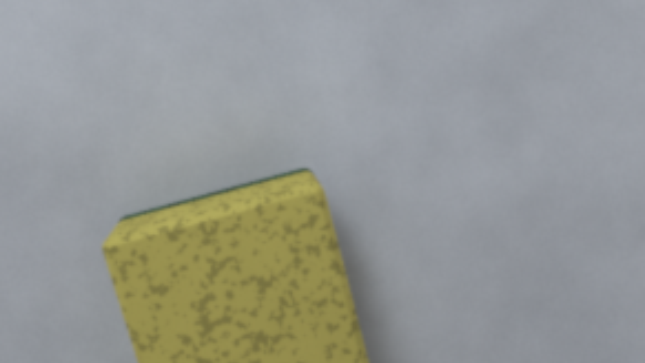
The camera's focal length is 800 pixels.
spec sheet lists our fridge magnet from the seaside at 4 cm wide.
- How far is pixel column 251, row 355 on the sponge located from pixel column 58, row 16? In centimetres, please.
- My estimate is 10.6 cm.
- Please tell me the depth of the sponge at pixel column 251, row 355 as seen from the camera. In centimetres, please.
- It's about 20.6 cm away.
